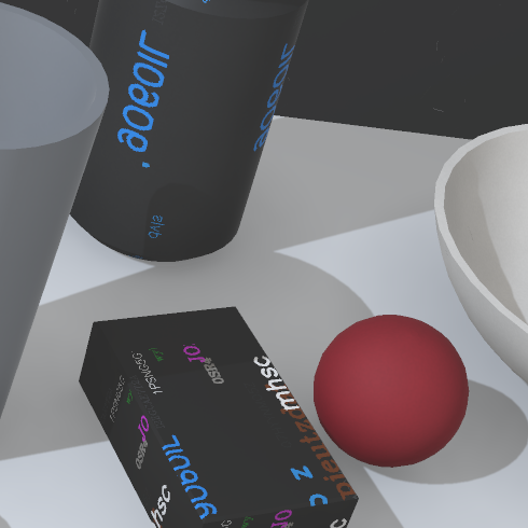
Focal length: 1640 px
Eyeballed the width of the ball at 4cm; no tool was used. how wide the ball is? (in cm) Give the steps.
Distance from the camera: about 45.2 cm
Edges: (314, 391), (468, 391)
Size in pixels = 468 - 314 = 154 px
Real size = distance from the camera * size in pixels / focal length = 45.2 * 154 / 1640 = 4.2 cm
